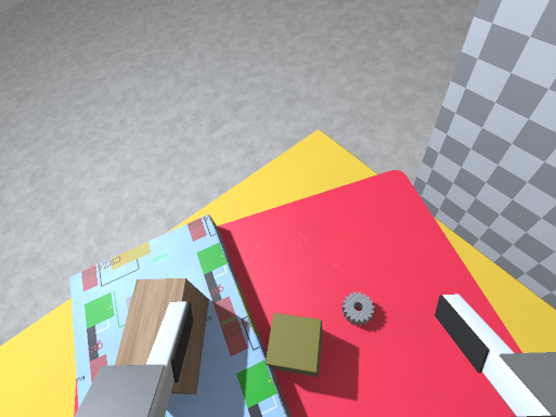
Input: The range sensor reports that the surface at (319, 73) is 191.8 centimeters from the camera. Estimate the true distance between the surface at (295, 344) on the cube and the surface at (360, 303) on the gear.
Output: Straight line: 7.5 centimeters.
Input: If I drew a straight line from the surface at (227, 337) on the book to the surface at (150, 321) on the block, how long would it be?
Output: 7.2 centimeters
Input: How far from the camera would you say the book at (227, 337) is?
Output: The camera is 27.8 centimeters from the book at (227, 337).
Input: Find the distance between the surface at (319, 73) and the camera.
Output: The camera is 191.8 centimeters from the surface at (319, 73).
